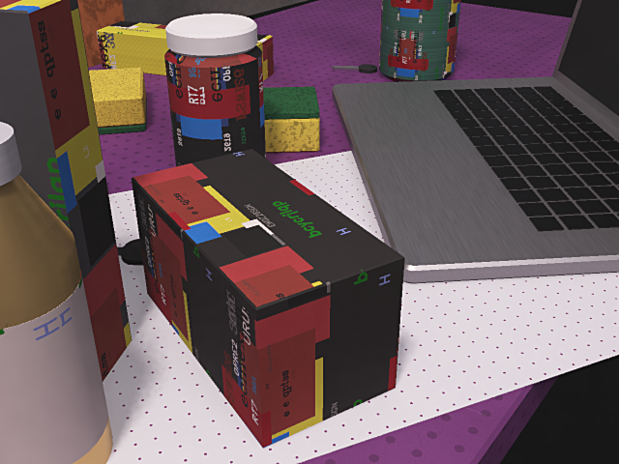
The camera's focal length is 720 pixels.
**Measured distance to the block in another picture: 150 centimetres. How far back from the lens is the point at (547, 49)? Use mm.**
825 millimetres

